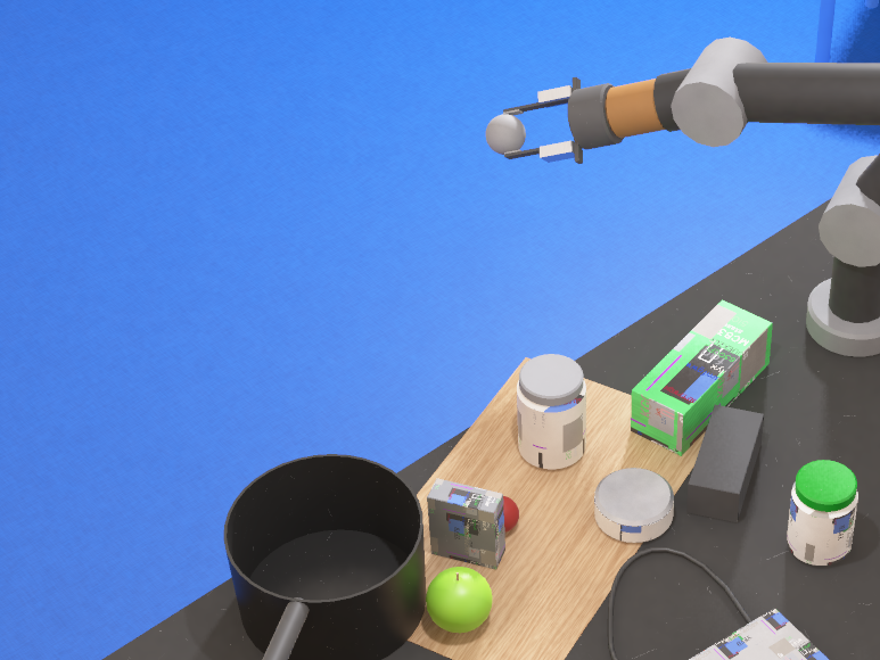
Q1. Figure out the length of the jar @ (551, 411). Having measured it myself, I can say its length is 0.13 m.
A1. 0.13 m.

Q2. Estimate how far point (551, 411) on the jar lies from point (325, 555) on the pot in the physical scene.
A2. Approximately 0.29 m.

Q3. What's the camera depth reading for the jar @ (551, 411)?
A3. Approximately 2.25 m.

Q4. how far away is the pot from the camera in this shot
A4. Approximately 2.22 m.

